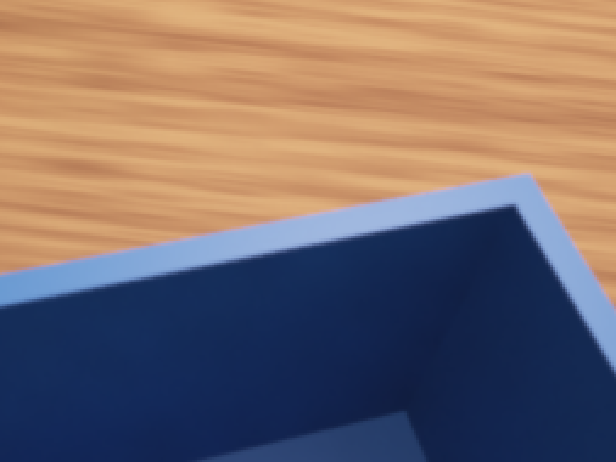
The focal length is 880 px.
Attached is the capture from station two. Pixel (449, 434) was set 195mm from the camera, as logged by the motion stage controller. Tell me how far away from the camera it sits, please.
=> 195mm
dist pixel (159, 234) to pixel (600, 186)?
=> about 133mm
